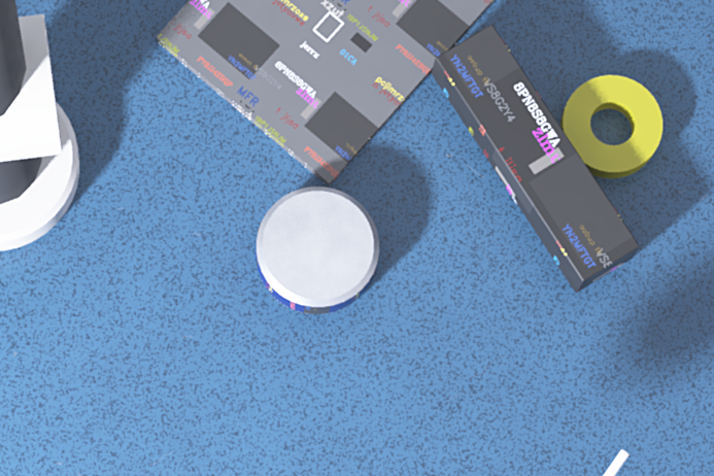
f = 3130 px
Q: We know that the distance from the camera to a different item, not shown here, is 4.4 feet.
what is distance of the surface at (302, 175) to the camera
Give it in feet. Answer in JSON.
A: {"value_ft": 7.2}
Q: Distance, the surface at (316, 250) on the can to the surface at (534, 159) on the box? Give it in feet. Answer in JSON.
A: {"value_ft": 0.5}
